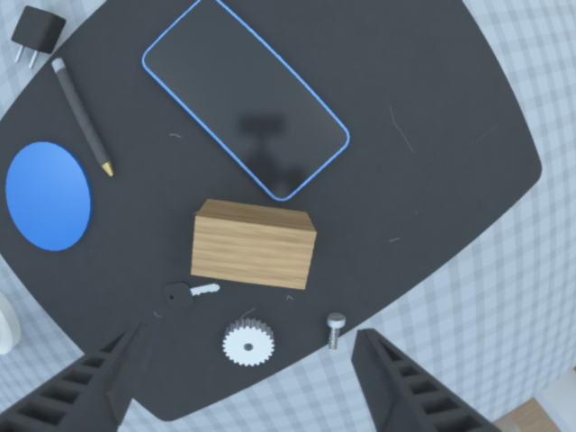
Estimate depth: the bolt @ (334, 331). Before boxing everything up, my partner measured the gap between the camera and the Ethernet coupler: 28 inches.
about 10.6 inches
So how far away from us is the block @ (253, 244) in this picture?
about 7.9 inches
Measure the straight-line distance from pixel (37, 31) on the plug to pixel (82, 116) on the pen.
about 3.2 inches
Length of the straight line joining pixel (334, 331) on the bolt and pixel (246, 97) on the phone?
about 7.9 inches
